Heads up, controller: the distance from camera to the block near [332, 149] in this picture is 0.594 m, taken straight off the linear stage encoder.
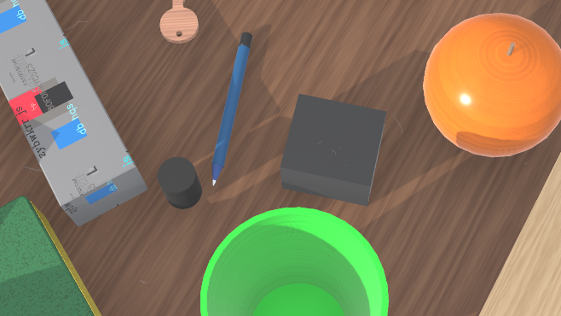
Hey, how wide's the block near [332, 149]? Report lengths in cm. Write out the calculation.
Depth ~ 59.4 cm (as stated)
Edge pixels: (287, 139), (377, 159)
Size in pixels = sqrt((377 - 287)**2 + (159 - 139)**2) = 92 px
Focal length ~ 870 px
Actual size = depth * size in pixels / focal length = 59.4 * 92 / 870 = 6.3 cm
